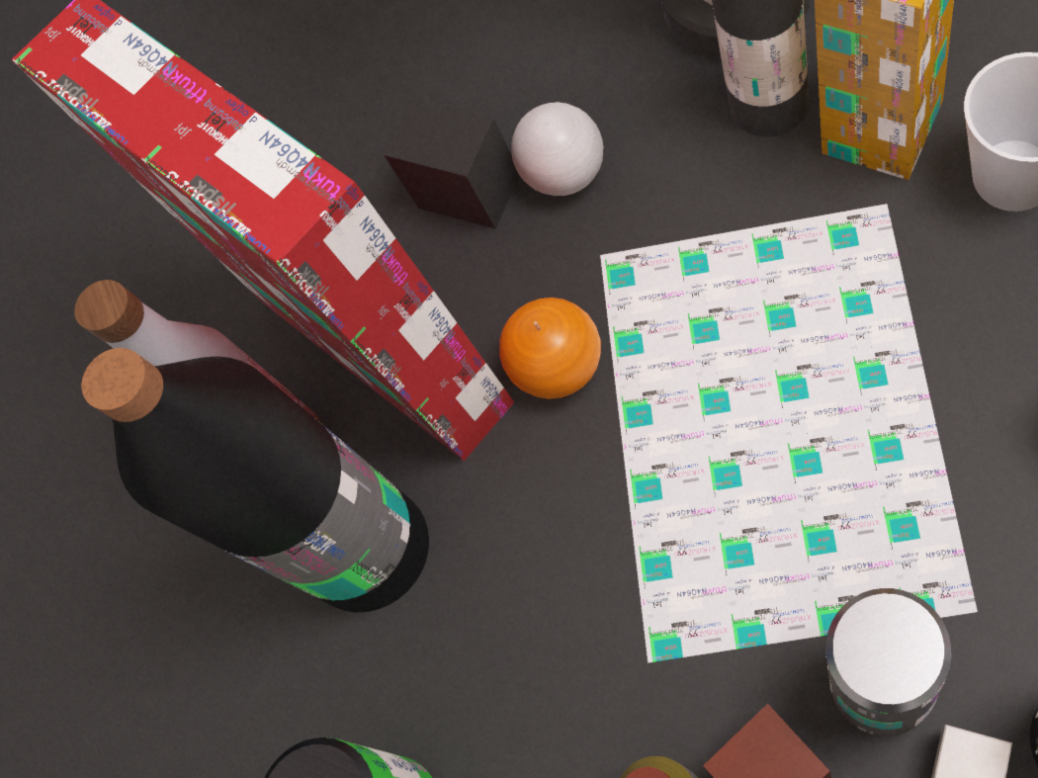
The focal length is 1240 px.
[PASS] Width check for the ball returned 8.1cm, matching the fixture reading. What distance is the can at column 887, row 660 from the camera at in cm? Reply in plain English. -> It's 81.9 centimetres away.
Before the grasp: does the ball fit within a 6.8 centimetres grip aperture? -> No.
